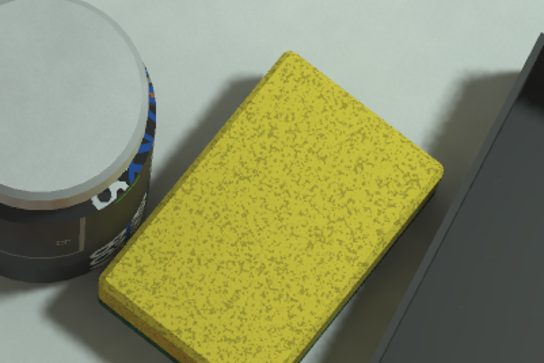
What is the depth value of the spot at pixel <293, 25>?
About 111.4 cm.
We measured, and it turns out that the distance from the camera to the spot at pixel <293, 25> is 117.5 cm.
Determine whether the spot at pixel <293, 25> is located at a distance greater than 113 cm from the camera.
Yes.
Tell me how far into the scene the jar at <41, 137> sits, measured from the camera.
About 105.3 cm.
